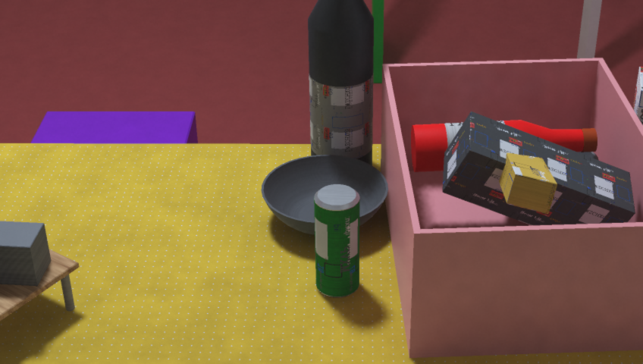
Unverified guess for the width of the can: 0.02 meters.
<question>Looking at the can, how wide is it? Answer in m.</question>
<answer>About 0.05 meters.</answer>
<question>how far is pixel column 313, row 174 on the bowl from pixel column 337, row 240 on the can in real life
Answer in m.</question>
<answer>About 0.25 meters.</answer>
